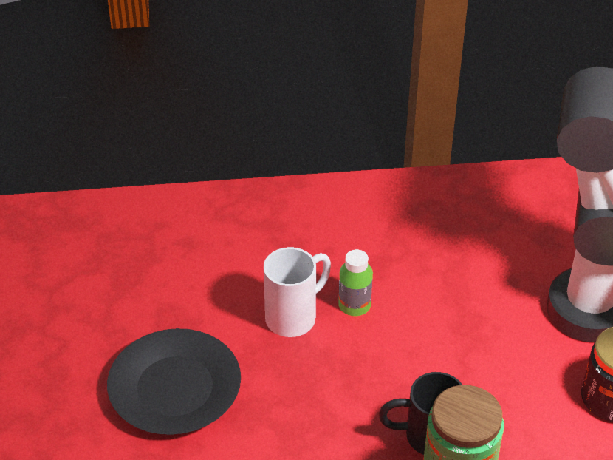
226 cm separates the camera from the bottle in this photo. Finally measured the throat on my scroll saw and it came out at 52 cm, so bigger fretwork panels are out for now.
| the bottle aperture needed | 6 cm. |
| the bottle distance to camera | 226 cm. |
